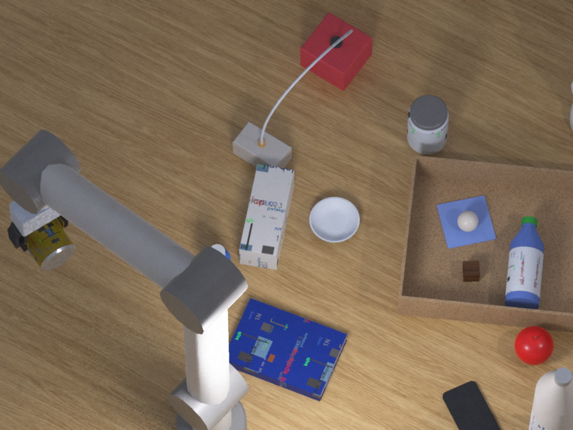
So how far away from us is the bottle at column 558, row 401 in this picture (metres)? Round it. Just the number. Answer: 5.2
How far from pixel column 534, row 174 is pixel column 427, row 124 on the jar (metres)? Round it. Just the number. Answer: 0.2
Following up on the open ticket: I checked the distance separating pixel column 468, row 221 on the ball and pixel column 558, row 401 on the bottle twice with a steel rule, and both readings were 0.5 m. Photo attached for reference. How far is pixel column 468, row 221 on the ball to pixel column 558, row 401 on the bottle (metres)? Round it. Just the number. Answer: 0.5
